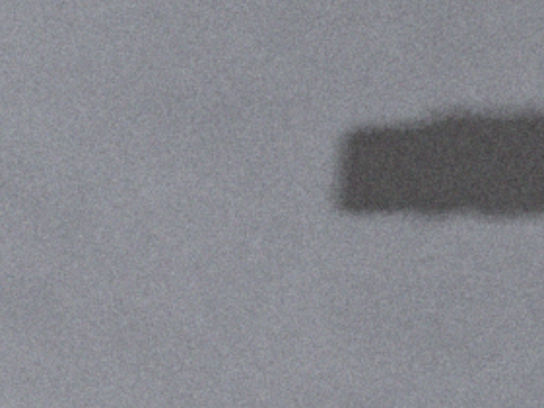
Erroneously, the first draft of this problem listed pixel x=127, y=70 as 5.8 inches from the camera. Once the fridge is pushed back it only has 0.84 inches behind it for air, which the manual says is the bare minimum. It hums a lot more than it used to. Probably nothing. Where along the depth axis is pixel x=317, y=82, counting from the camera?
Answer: 6.5 inches
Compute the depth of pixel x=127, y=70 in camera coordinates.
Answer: 6.3 inches
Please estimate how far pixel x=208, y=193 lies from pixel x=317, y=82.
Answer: 1.3 inches
